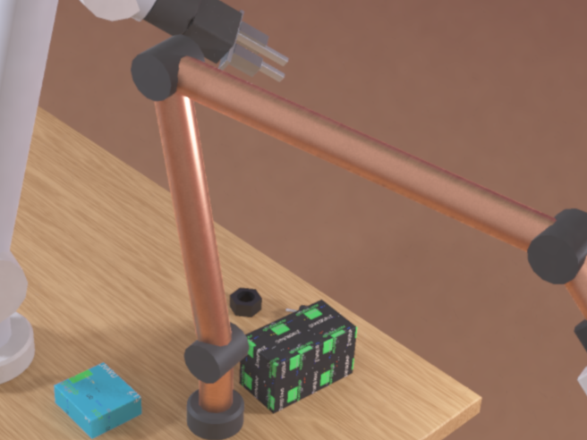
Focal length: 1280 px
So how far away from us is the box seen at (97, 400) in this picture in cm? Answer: 154.6 centimetres
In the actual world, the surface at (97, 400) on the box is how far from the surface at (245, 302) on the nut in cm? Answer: 27.2 centimetres
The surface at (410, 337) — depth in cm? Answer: 271.8 centimetres
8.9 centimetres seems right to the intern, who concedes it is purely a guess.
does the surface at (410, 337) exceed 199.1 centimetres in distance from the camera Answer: yes
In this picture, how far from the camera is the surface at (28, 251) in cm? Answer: 183.7 centimetres
